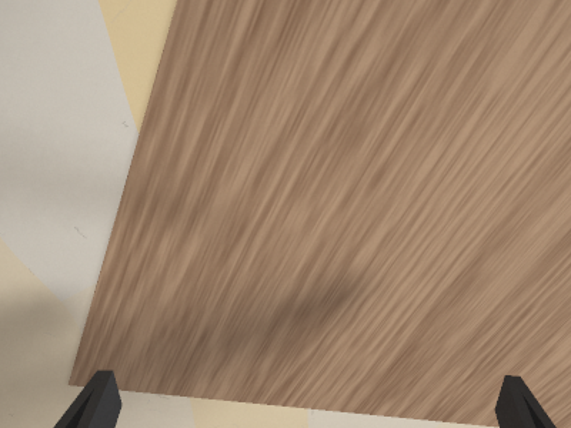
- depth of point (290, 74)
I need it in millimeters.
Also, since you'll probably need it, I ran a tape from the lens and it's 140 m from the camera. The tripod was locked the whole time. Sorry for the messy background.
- Roughly 140mm. The 140 m figure must have the wrong number or unit.
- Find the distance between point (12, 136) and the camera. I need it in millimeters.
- 146mm.
